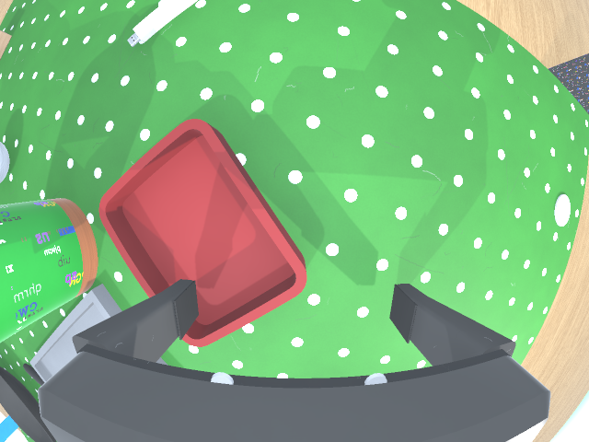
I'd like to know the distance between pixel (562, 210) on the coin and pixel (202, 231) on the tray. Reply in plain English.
Pixel (562, 210) on the coin and pixel (202, 231) on the tray are 25.4 cm apart.
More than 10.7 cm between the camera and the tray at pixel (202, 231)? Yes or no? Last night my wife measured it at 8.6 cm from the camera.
No
